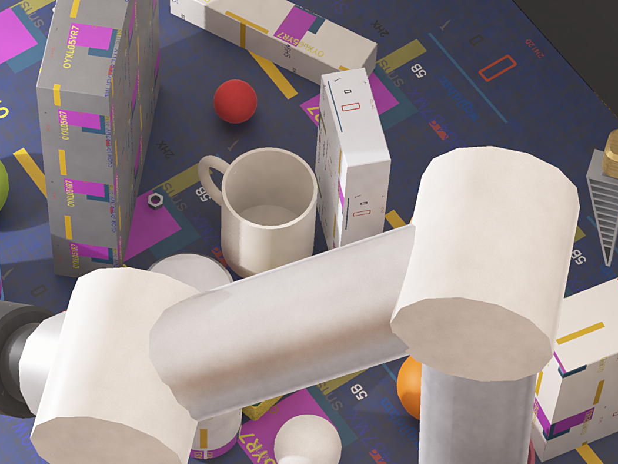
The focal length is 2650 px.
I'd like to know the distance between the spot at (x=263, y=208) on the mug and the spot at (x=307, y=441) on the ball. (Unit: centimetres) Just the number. 26
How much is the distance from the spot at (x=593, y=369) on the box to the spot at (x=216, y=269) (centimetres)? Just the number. 36
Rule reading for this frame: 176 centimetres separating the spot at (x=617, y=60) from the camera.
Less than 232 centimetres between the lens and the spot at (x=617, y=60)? yes
